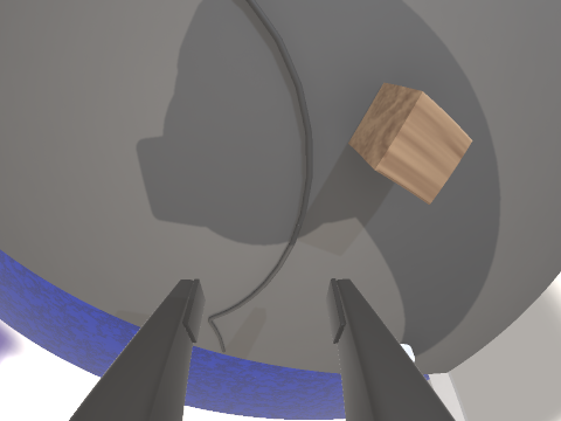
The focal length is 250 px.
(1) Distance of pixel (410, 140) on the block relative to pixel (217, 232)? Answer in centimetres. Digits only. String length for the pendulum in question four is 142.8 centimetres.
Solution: 11.7
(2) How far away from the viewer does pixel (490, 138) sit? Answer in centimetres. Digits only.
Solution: 12.7
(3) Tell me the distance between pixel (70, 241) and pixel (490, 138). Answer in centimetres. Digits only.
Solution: 31.6
